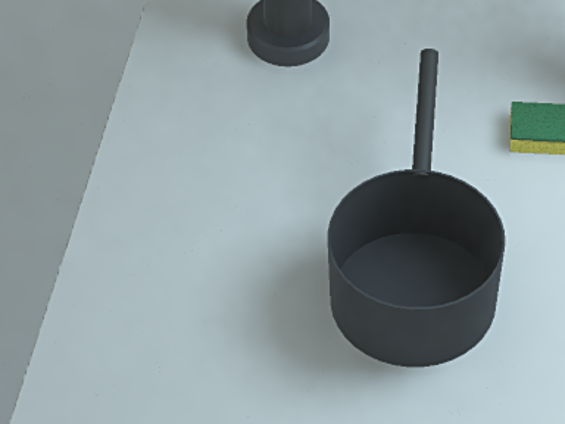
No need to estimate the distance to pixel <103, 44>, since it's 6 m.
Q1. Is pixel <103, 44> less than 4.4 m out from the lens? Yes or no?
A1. No.

